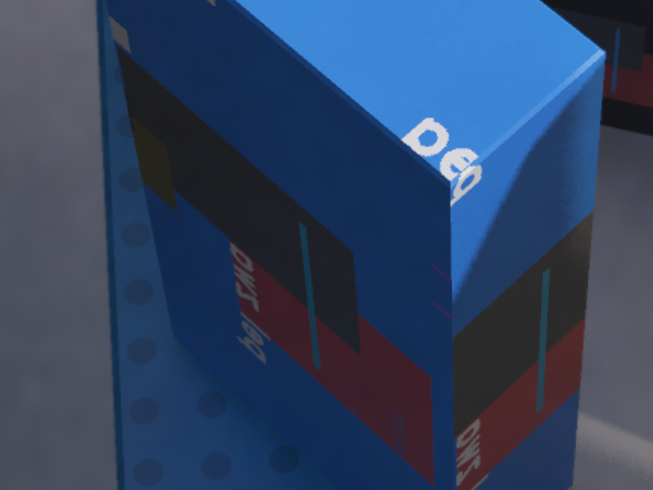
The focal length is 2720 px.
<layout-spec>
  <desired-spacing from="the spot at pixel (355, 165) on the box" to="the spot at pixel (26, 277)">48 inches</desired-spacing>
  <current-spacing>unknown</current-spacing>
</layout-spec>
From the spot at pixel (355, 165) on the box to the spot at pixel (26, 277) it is 37.7 inches.
